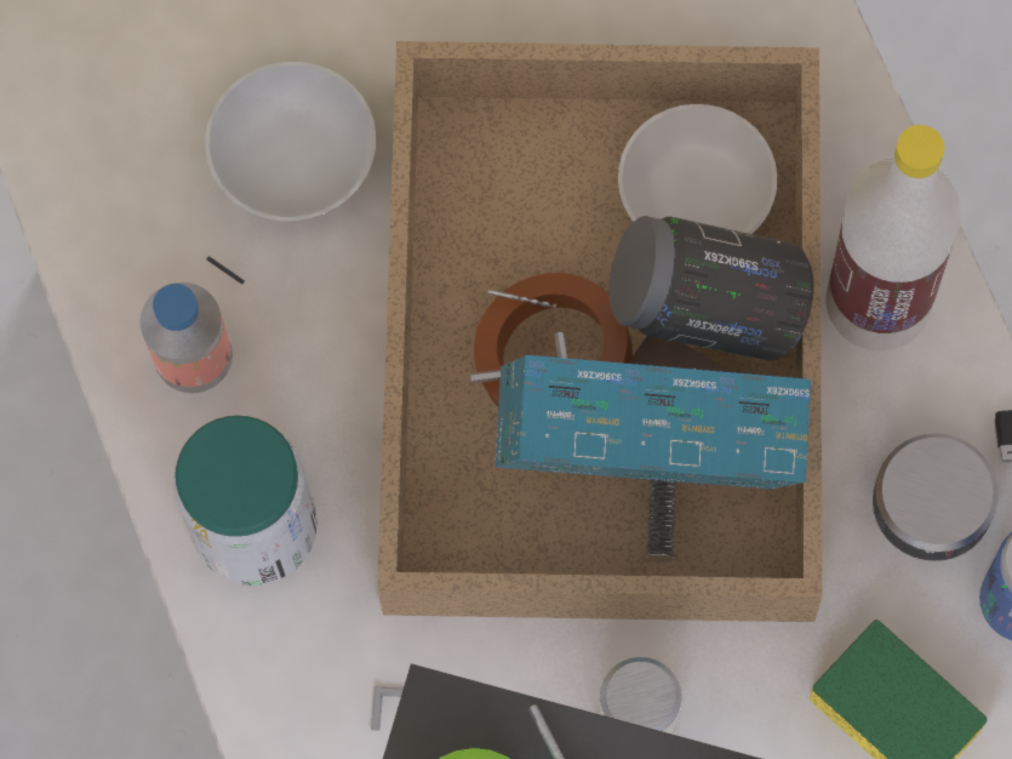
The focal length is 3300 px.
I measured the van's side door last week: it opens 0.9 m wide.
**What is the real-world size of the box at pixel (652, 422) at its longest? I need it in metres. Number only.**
0.2

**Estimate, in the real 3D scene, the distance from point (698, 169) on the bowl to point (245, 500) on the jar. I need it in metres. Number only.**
0.4

